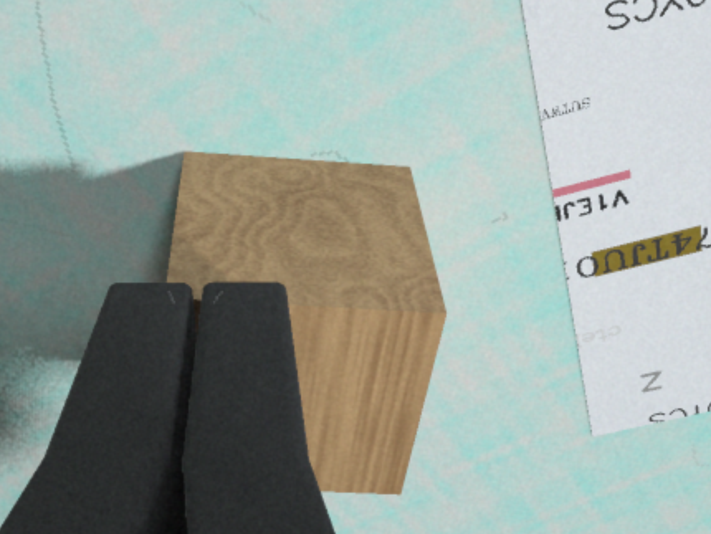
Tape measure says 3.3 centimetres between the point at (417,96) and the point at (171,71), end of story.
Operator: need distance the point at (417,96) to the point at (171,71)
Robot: 3.3 centimetres
